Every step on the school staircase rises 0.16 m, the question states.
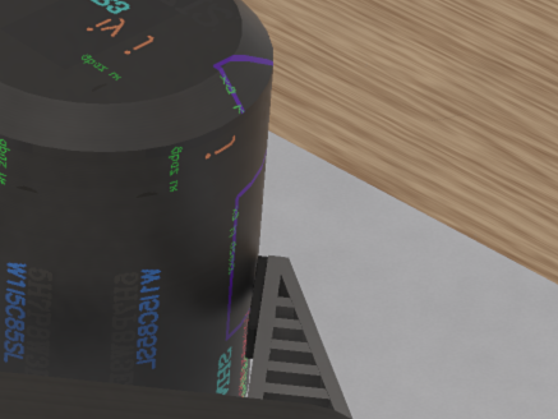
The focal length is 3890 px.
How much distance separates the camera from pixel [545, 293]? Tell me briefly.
Roughly 0.943 m from the viewpoint.
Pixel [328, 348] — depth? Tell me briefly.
Approximately 0.917 m.
